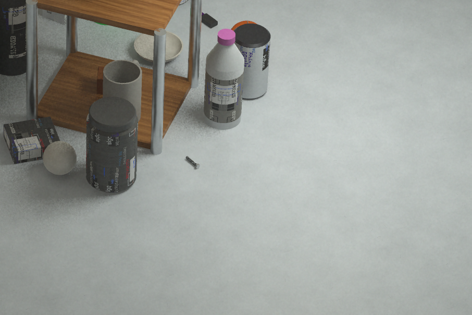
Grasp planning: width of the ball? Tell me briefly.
The width across the ball works out to 0.06 m.
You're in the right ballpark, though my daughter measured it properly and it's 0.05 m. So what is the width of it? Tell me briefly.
The width across the ball works out to 0.05 m.
